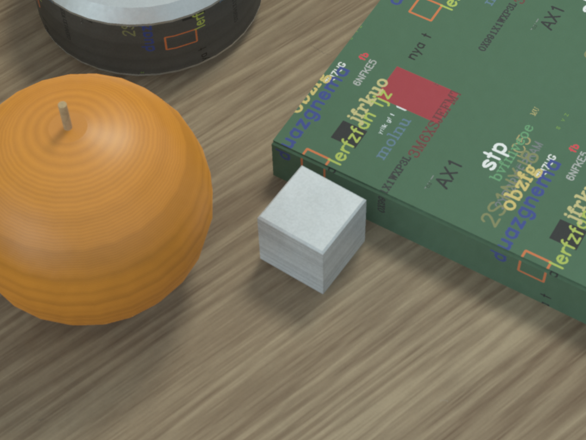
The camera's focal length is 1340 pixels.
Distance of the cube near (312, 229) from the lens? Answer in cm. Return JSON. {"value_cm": 41.9}
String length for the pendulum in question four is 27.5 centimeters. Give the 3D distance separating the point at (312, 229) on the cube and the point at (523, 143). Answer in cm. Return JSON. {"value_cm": 8}
